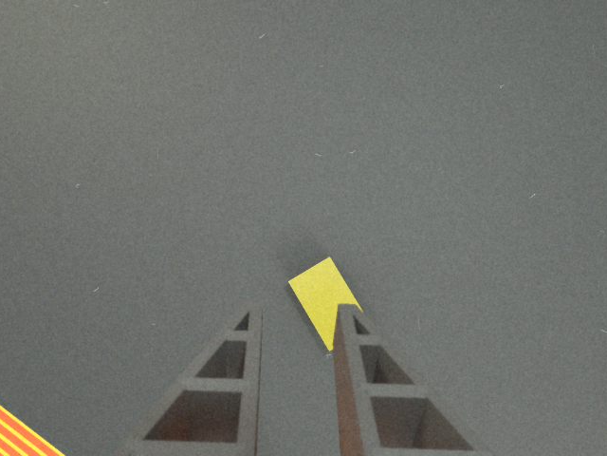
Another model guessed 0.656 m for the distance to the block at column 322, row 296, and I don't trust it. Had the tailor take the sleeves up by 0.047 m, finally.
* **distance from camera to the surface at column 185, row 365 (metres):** 0.414
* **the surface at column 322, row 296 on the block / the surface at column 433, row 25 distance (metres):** 0.241
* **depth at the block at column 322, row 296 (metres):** 0.39
